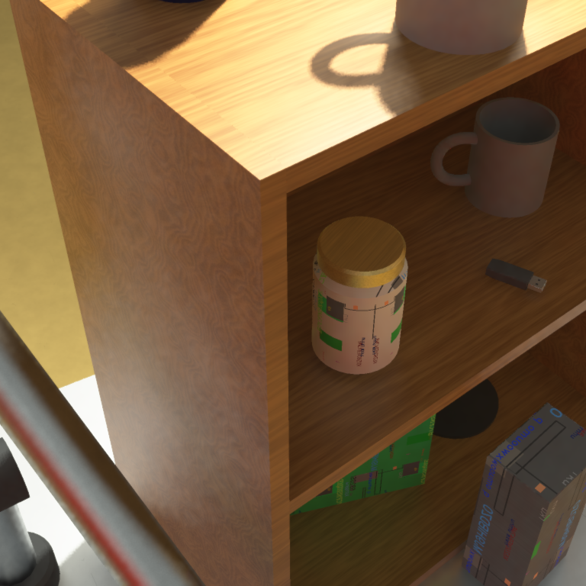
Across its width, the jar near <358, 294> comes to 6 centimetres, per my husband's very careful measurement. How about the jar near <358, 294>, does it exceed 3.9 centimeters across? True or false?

true

